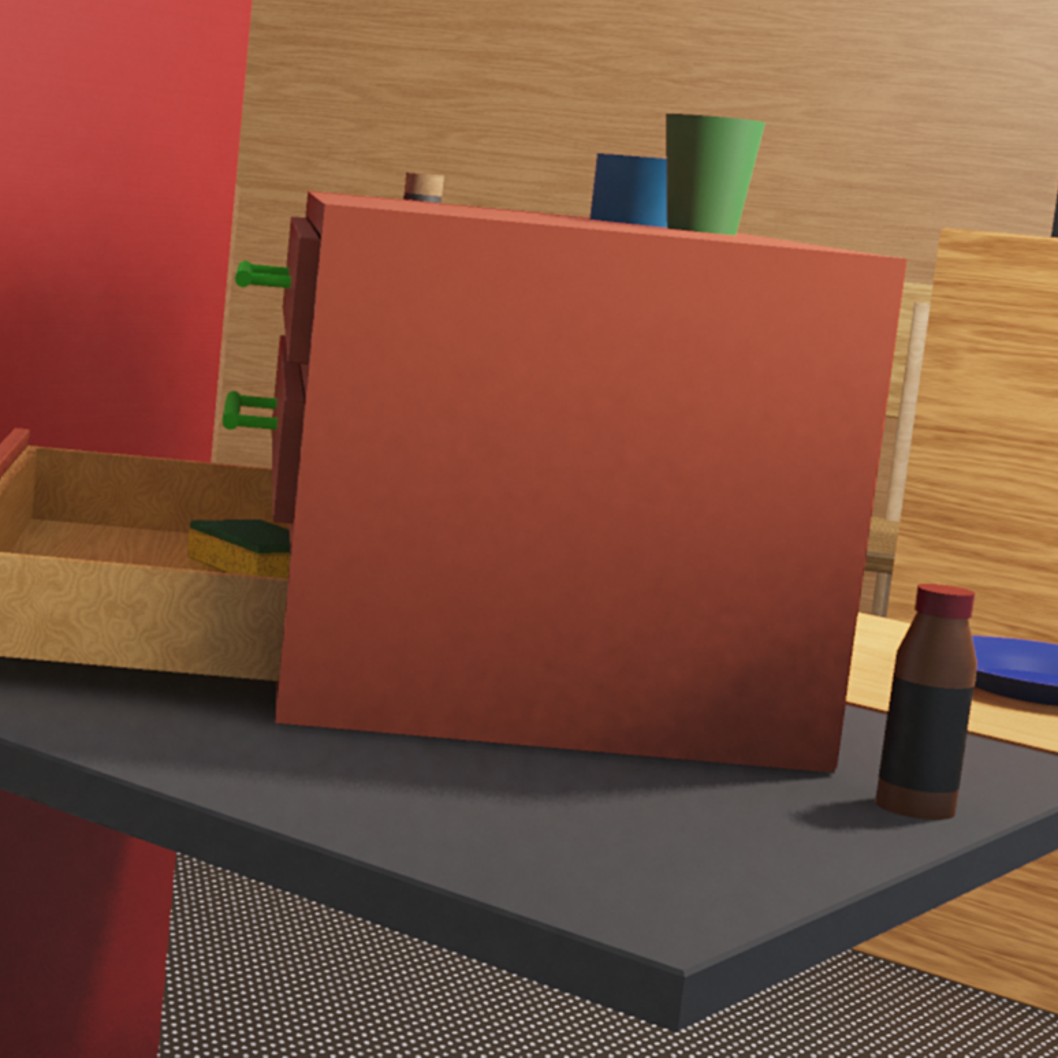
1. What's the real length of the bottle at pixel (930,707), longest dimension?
12.4 cm.
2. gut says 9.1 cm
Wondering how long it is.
12.4 cm.
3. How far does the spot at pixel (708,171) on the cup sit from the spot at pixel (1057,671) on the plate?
44.1 cm.
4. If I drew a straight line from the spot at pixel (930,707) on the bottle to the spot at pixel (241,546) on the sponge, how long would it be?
53.5 cm.
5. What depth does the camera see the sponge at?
155.2 cm.
